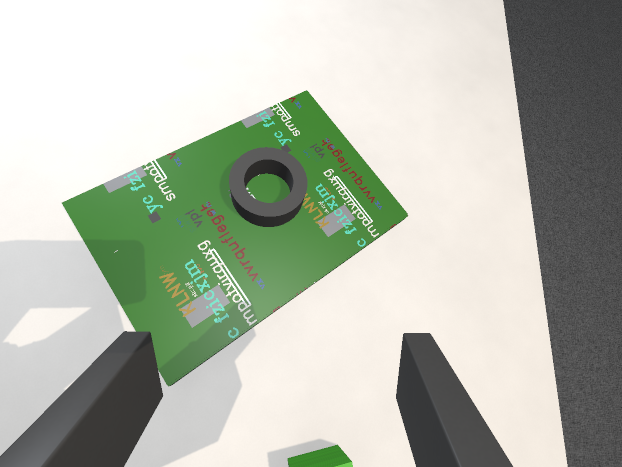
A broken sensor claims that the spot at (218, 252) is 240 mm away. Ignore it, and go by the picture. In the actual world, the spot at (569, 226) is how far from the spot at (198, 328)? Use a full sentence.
In the real scene, the spot at (569, 226) and the spot at (198, 328) are separated by 1260 mm, point to point.
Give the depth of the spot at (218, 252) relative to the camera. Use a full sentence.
In camera coordinates, the spot at (218, 252) has a depth of 207 mm.
